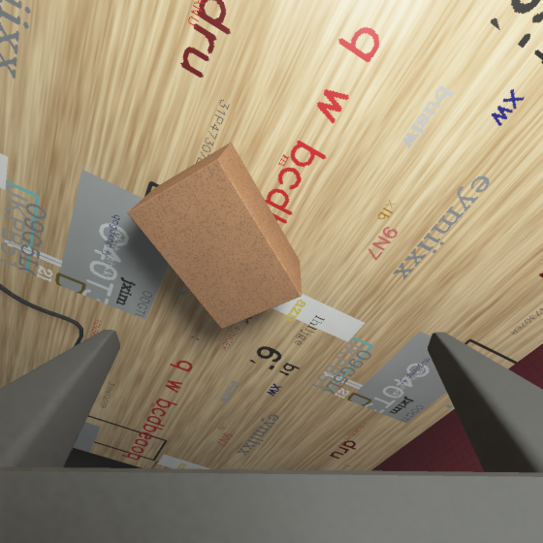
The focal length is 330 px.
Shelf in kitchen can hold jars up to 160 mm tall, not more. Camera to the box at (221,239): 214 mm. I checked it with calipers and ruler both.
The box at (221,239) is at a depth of 214 mm.
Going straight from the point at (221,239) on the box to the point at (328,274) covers 114 mm.
